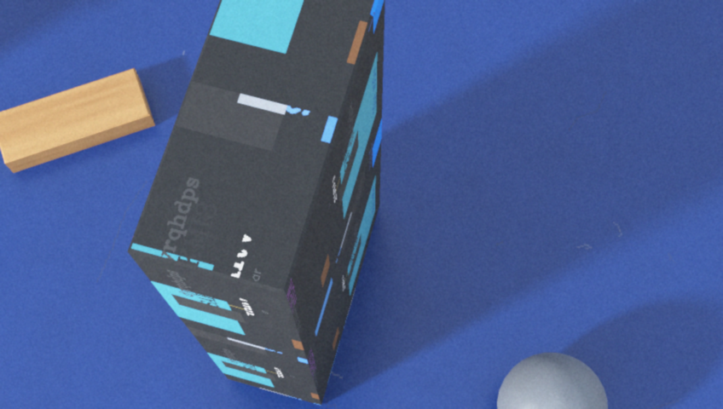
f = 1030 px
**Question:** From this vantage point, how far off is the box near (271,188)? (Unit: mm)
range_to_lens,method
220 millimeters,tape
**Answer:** 220 millimeters

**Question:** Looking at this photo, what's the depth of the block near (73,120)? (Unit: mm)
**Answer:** 392 millimeters

